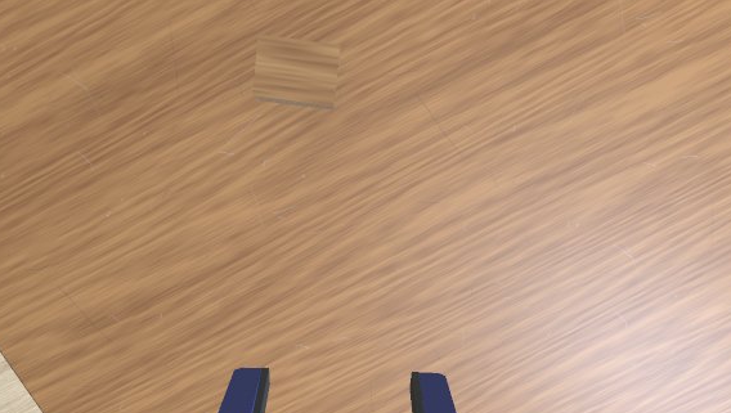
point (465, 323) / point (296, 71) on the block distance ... 14.5 cm
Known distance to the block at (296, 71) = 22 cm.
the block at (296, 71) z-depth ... 22 cm
